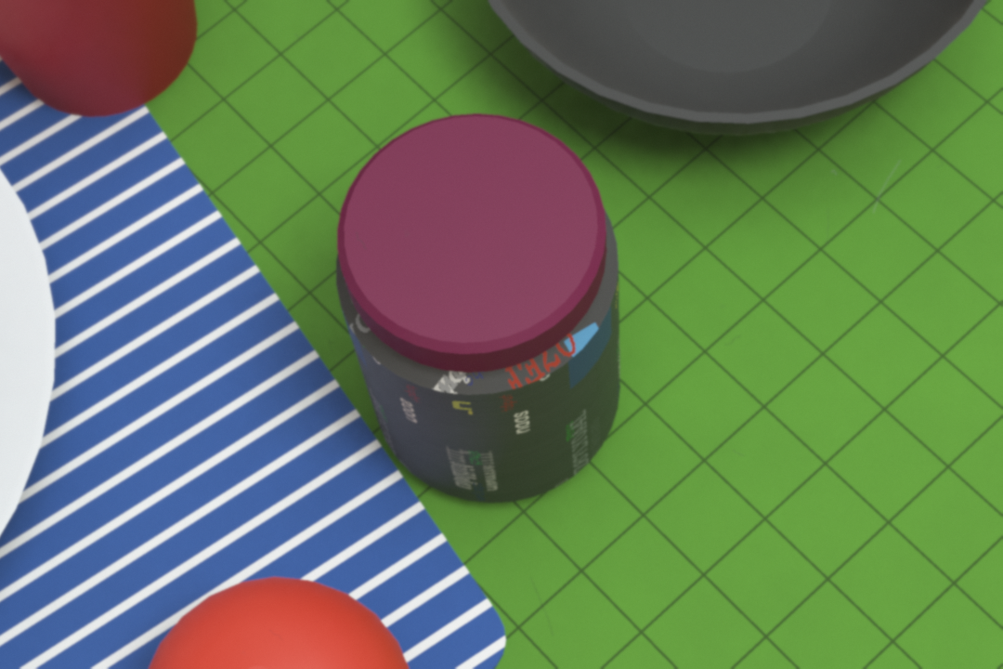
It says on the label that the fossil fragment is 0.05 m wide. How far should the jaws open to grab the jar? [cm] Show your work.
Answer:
Depth ≈ 47.4 cm
Opposite edges: (342, 309), (619, 306)
Span in pixels = √((619 - 342)² + (309 - 306)²) = 277 px
Focal length ≈ 1930 px
Real span = depth × span in pixels / focal length = 47.4 × 277 / 1930 = 6.8 cm
